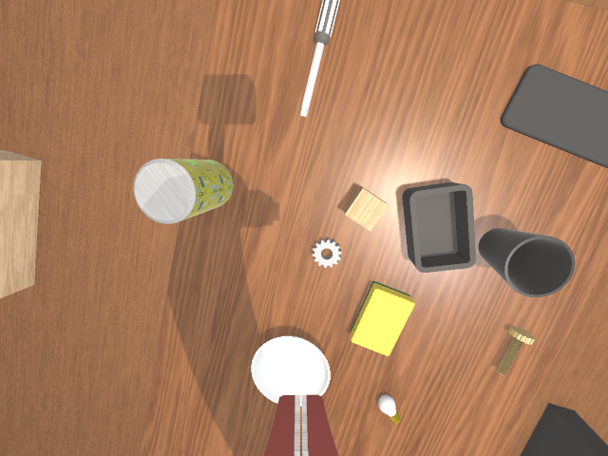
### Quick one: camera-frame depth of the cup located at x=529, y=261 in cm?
36.8

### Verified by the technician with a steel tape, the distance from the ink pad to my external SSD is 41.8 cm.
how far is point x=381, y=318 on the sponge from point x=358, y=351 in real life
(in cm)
8

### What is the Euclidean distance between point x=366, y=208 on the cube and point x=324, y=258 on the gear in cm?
9.3

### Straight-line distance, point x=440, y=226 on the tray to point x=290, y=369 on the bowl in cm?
30.4

